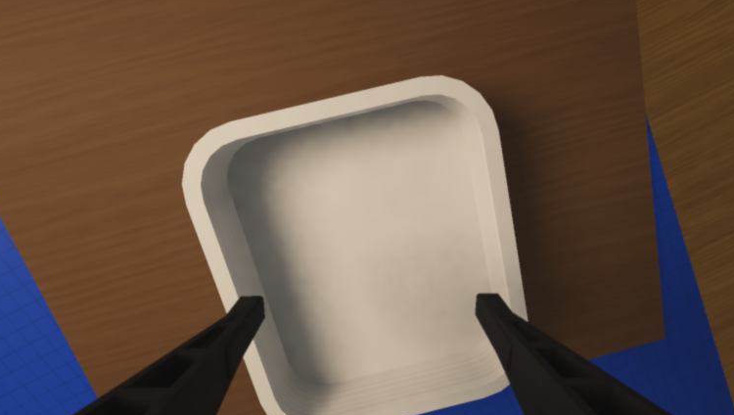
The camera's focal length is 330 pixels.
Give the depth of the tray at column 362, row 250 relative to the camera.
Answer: 185 mm
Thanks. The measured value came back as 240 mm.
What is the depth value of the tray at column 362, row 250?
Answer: 240 mm
